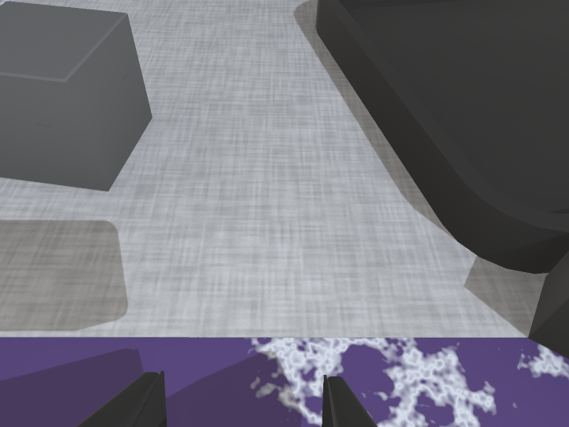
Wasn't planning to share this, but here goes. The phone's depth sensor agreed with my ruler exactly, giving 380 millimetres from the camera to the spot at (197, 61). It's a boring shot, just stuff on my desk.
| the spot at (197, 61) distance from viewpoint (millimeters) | 380 |
